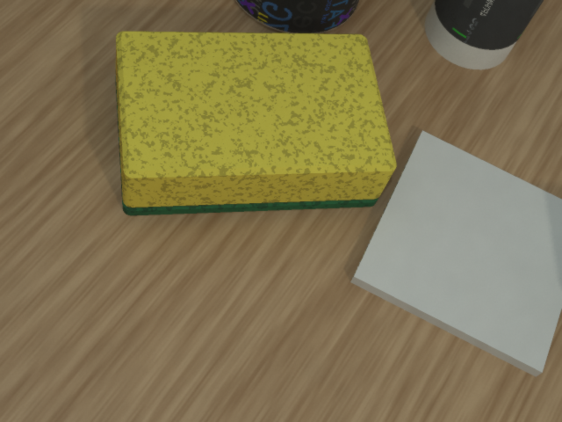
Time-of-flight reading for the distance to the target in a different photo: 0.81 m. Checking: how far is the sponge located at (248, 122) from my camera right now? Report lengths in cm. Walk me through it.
True size: about 7.4 cm
Opposite edges: (252, 32), (259, 210)
Apparent size = sqrt((259 - 252)^2 + (210 - 32)^2) = 178 px
Focal length: about 820 px
Distance from the camera = focal length * true size / apparent size = 820 * 7.4 / 178 = 34.1 cm
